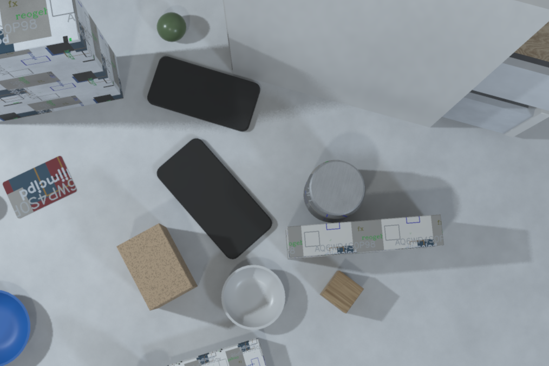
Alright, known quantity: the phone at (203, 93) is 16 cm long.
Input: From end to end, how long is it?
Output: The answer is 16 cm.
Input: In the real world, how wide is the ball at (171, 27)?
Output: 4.3 cm
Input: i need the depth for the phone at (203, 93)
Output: It's 128.8 cm away.
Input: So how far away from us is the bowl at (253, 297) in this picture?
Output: 124.7 cm from the camera.
